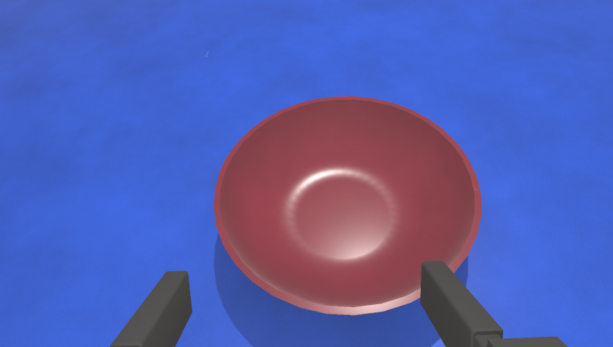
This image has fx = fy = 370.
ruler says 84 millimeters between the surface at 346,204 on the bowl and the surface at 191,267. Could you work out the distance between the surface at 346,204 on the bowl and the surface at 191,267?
84 millimeters
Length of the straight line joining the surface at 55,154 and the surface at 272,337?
187 millimeters
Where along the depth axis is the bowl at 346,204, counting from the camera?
195 millimeters
